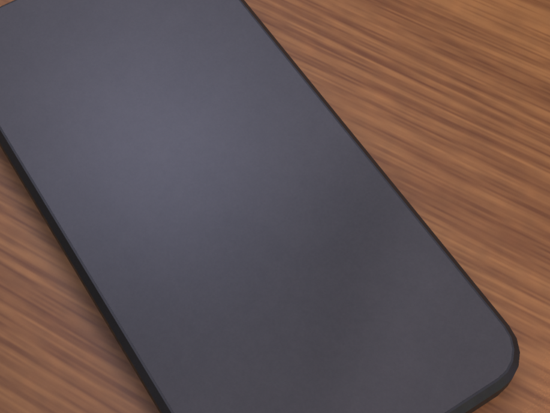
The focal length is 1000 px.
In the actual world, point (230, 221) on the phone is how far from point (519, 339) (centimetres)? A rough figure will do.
~7 cm.
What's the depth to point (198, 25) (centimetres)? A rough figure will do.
~26 cm.
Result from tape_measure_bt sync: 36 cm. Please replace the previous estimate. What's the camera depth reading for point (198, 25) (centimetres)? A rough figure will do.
36 cm.
